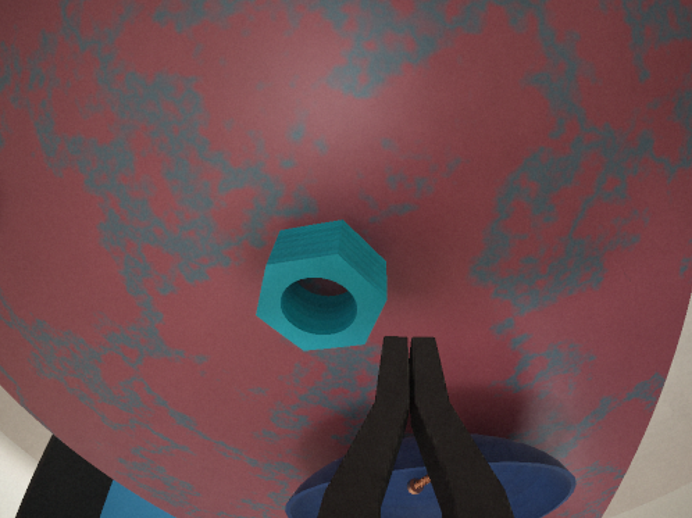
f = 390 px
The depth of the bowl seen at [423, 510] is 254 millimeters.
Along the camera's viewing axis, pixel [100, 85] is 103 millimeters out.
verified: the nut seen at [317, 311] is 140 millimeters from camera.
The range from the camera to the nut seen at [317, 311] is 140 millimeters.
